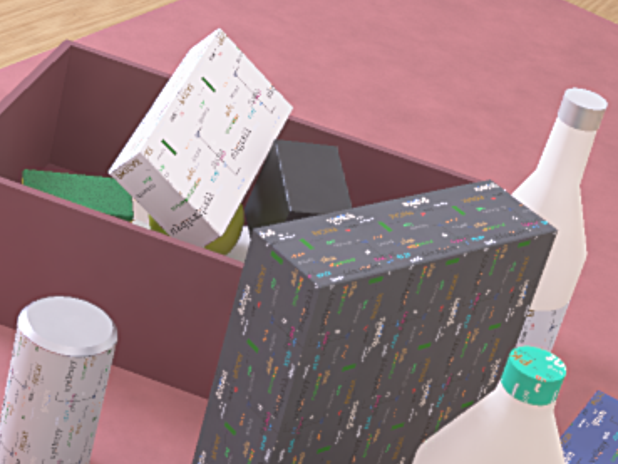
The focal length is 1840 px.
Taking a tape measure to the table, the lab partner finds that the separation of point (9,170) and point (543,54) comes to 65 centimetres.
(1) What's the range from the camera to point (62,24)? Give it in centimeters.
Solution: 304 centimetres
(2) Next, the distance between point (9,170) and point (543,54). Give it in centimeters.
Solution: 65 centimetres
